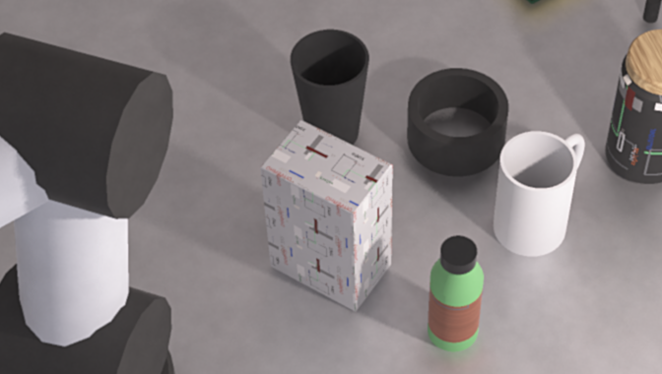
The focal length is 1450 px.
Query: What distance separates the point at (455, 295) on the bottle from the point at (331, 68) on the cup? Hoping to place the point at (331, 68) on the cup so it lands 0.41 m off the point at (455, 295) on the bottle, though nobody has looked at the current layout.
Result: 0.29 m.
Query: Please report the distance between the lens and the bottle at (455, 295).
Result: 1.18 m.
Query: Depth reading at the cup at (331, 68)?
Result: 1.37 m.
